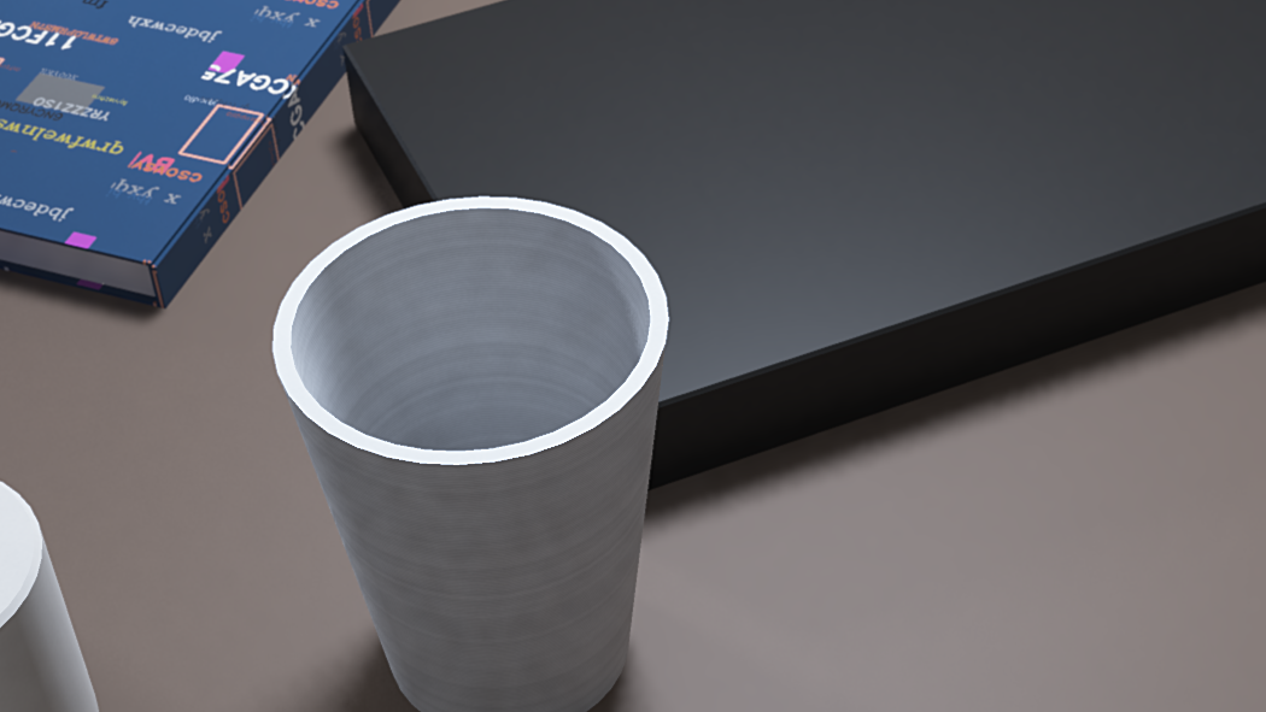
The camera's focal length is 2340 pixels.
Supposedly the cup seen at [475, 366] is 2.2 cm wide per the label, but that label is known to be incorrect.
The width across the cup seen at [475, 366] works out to 6.1 cm.
